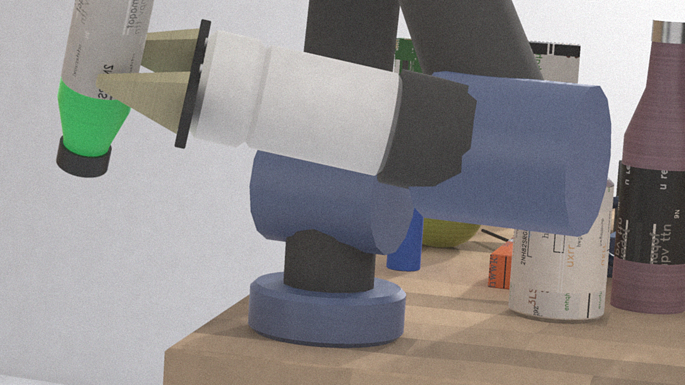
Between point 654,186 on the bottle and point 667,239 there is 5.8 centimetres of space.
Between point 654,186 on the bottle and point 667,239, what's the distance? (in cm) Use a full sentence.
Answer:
A straight line from point 654,186 on the bottle to point 667,239 would be 5.8 cm long.
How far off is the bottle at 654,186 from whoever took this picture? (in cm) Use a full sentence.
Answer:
Seen from the camera, the bottle at 654,186 lies at a depth of 210.4 cm.
